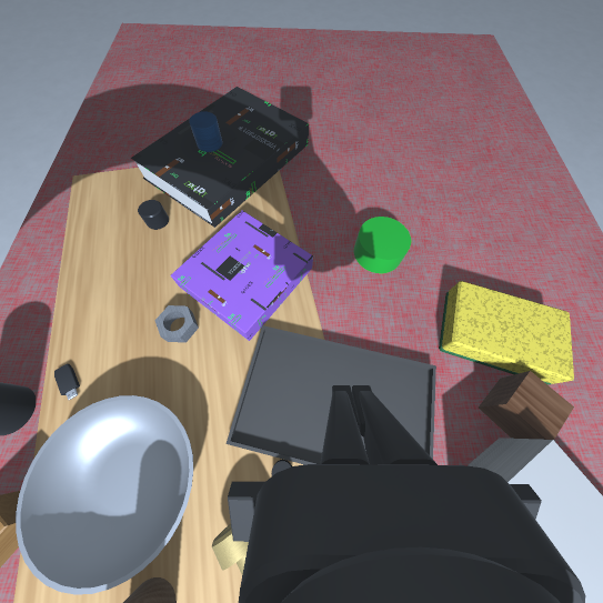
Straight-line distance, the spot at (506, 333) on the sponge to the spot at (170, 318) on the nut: 12.7 inches.
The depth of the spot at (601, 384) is 11 inches.
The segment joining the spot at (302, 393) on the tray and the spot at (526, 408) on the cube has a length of 7.2 inches.
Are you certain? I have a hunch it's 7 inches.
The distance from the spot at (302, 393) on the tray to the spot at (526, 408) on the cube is 7.2 inches.
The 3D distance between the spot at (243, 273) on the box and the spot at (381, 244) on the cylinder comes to 5.8 inches.
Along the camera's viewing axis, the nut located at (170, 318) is 11.3 inches out.
